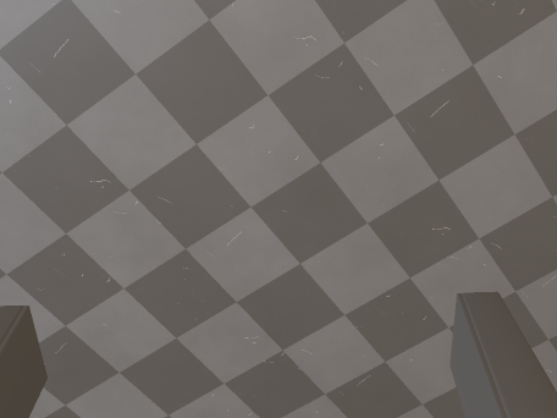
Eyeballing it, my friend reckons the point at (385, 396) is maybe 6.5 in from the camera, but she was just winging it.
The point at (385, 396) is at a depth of 19.4 in.
